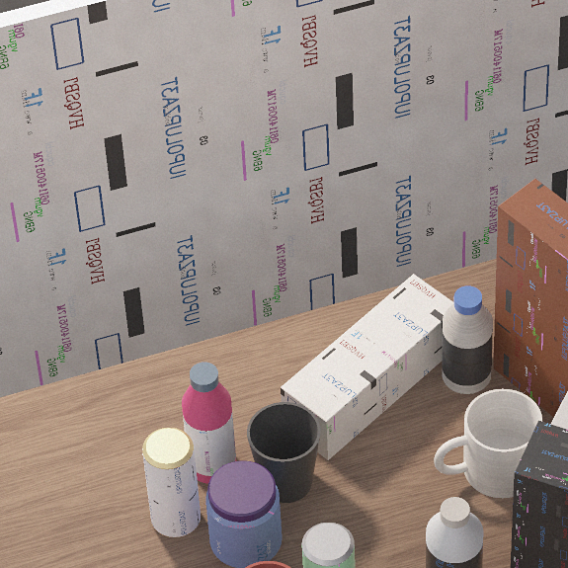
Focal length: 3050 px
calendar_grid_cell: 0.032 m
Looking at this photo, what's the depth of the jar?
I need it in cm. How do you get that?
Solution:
Actual size ~ 7.6 cm
Opposite edges: (207, 517), (280, 511)
Size in the image = sqrt((280 - 207)**2 + (517 - 511)**2) = 73 px
Depth = focal length * actual size / size in the image = 3050 * 7.6 / 73 = 317.5 cm
